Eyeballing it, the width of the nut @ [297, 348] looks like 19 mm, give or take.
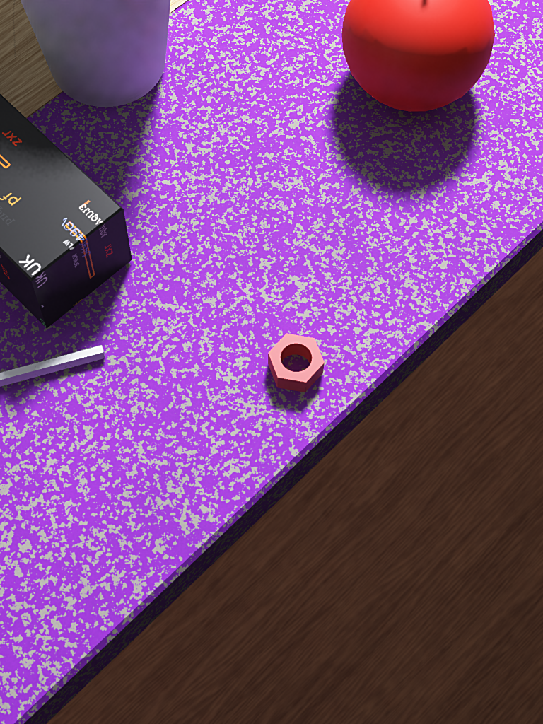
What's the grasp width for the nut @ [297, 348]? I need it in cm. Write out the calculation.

Distance from the camera ≈ 49.9 cm
Opposite edges: (268, 358), (323, 367)
Apparent size = √((323 − 268)² + (367 − 358)²) = 56 px
Focal length ≈ 1290 px
Actual size = distance from the camera × apparent size ÷ focal length = 49.9 × 56 ÷ 1290 = 2.2 cm
